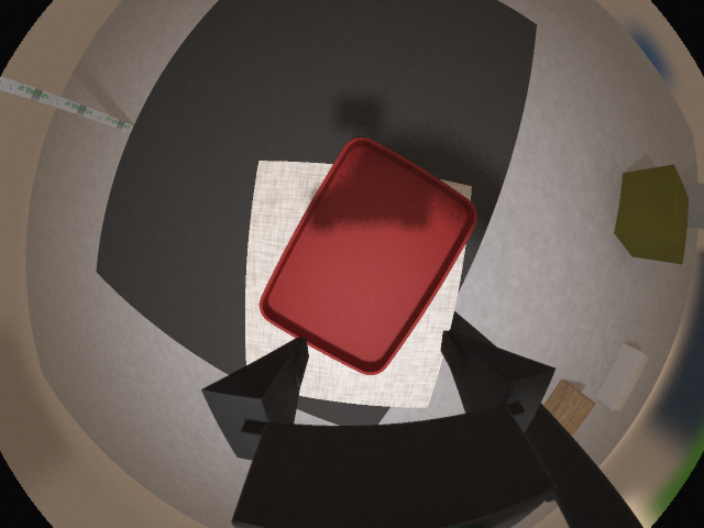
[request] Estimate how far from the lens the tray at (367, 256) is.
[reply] ~0.368 meters
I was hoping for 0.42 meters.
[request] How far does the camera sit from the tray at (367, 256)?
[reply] ~0.368 meters
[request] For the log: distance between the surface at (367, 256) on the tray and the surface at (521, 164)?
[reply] ~1.221 meters
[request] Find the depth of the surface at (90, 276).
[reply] ~1.211 meters
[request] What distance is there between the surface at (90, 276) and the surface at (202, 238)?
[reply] ~2.053 meters
